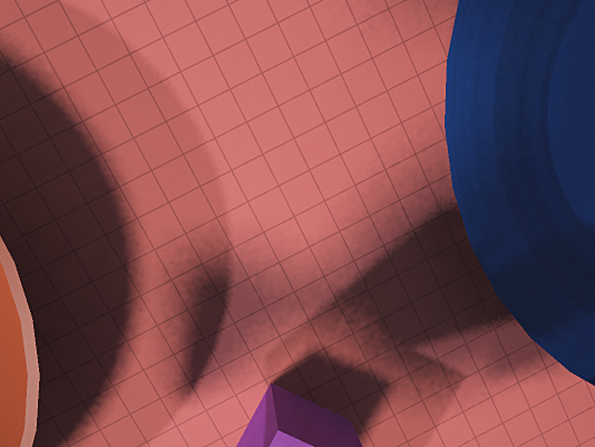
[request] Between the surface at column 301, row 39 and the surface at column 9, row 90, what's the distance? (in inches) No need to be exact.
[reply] 4 inches or so.
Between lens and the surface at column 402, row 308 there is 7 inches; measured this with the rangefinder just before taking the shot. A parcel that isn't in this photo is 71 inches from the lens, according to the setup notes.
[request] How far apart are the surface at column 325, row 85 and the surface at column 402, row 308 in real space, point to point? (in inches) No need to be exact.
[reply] It comes to 3 inches.
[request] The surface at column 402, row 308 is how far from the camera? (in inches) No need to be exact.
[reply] That's 7 inches.
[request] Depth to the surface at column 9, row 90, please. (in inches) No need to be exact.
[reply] The camera is 6 inches from the surface at column 9, row 90.
